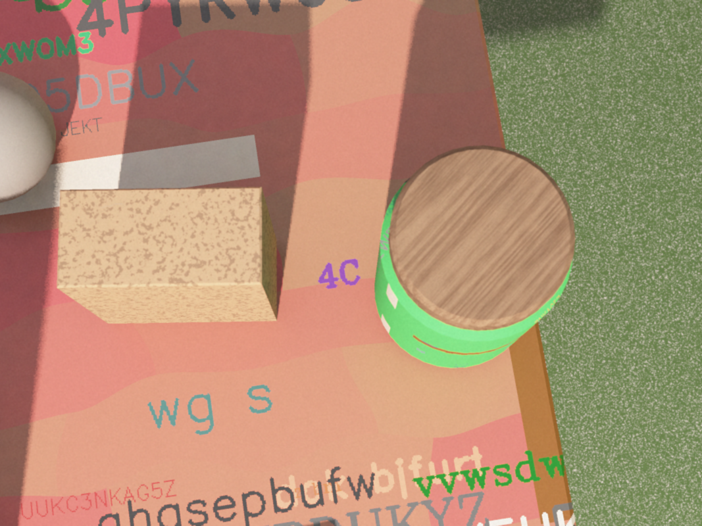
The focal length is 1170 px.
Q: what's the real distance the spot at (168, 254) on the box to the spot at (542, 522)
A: 20 centimeters
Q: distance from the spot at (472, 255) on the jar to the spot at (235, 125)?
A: 17.2 centimeters
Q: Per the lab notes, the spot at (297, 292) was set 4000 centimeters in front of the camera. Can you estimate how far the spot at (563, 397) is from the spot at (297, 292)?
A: 80.7 centimeters
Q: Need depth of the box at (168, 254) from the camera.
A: 42.2 centimeters
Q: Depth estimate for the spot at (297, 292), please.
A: Roughly 51.5 centimeters. The 4000 centimeters figure must have the wrong number or unit.
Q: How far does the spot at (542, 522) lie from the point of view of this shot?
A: 49.7 centimeters
